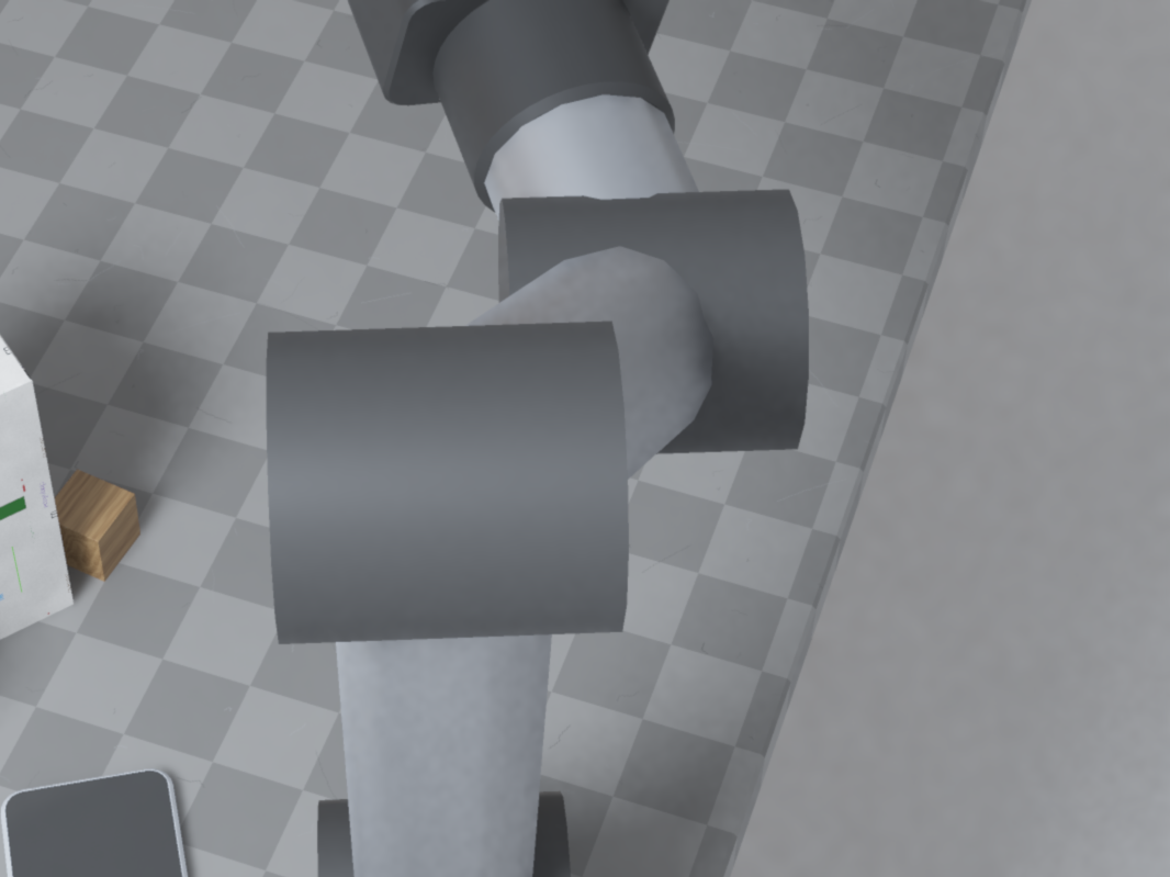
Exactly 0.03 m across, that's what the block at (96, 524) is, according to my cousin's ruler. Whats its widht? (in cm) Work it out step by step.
Physical span = 3.0 cm (your figure)
No estimate is needed, so the answer is 3.0 cm.
